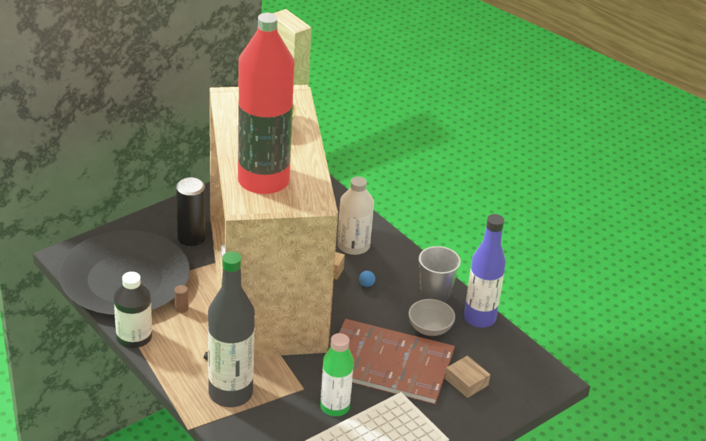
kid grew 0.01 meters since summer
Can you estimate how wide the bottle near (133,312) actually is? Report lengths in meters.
It's about 0.06 meters across.
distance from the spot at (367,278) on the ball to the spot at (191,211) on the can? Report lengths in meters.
About 0.35 meters, straight-line.
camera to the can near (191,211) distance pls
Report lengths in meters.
I'd estimate 2.6 meters.
